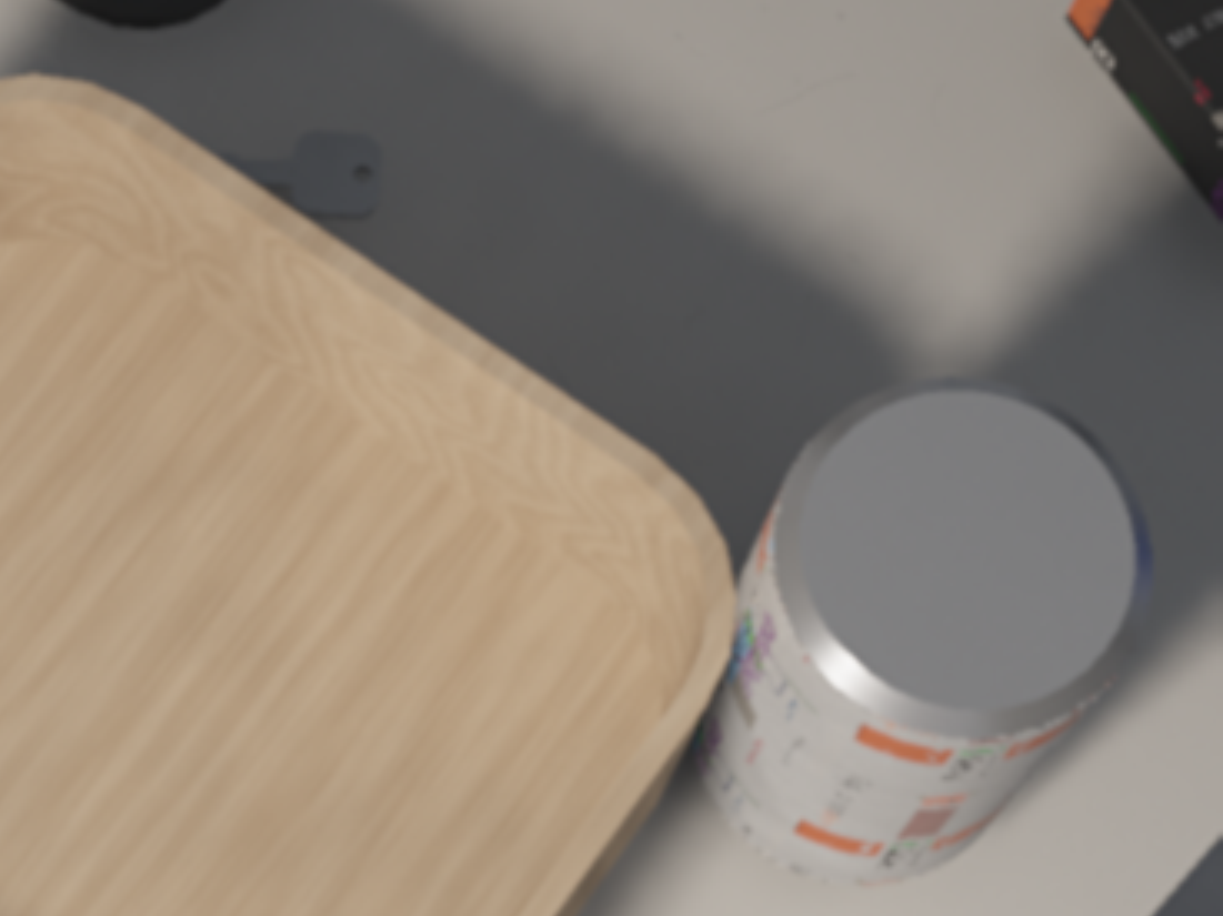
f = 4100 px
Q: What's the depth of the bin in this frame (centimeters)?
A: The depth is 82.2 cm.
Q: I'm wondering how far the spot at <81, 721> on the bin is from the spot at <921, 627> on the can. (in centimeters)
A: Around 18.9 cm.
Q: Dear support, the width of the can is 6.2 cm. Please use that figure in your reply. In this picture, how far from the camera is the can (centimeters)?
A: The camera is 70.9 cm from the can.
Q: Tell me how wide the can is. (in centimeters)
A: 6.2 cm wide.
